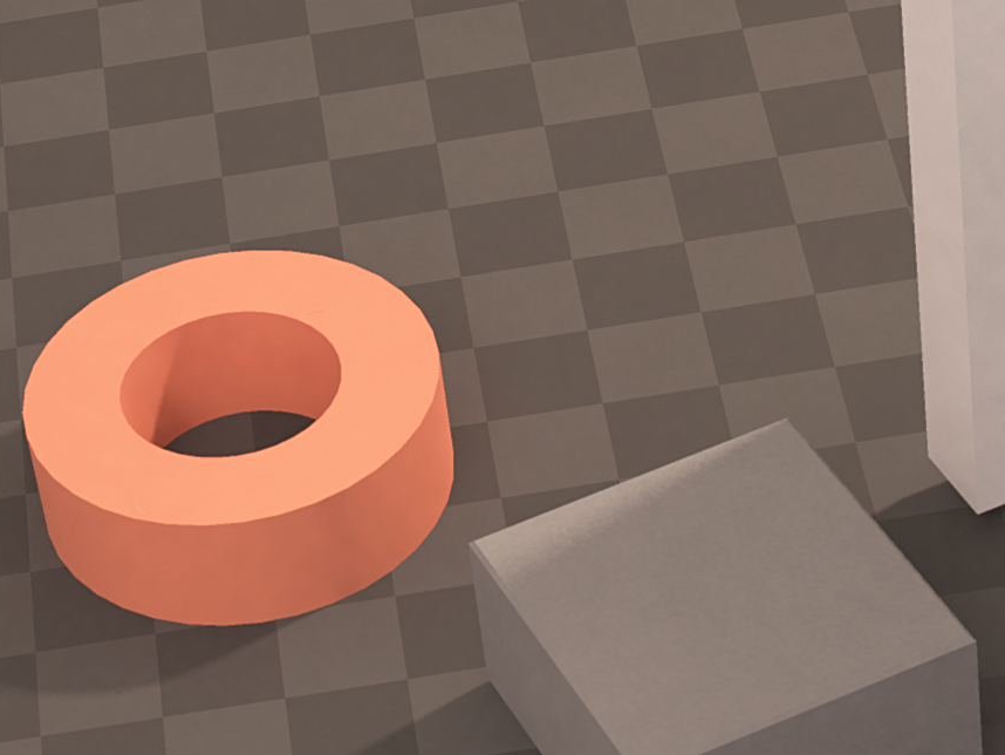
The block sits 60 cm from the camera.
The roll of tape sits 64.5 cm from the camera.
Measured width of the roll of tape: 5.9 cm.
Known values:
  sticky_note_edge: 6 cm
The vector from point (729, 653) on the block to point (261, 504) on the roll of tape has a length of 7.8 cm.
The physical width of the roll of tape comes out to 5.9 cm.
